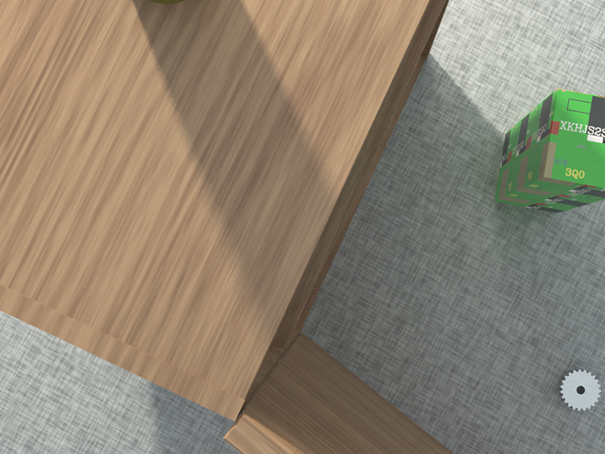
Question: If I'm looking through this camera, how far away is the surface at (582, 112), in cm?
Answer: 60.6

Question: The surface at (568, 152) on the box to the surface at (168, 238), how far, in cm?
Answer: 37.4

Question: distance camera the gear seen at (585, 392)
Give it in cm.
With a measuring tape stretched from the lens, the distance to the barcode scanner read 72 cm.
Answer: 77.6

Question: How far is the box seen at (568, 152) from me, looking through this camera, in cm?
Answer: 60.4

